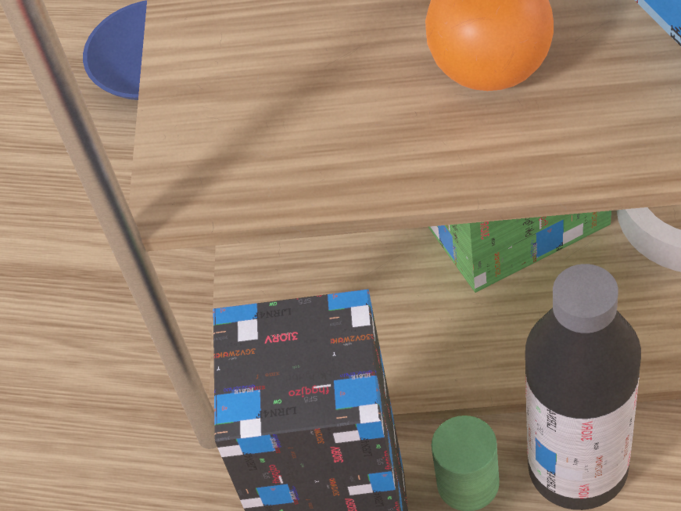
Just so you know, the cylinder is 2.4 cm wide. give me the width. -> 2.4 cm
